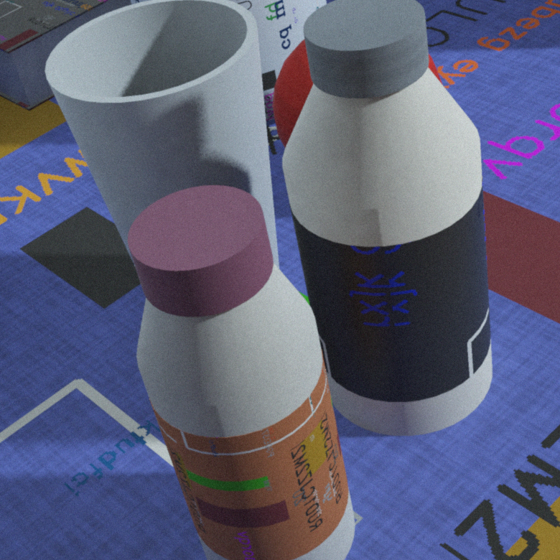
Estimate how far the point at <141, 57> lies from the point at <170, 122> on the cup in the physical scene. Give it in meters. 0.06
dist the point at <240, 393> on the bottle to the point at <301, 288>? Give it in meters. 0.146
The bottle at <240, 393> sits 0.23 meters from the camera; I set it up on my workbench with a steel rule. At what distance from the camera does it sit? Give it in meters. 0.23
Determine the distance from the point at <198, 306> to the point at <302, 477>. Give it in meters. 0.058
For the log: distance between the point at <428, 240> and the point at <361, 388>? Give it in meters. 0.059
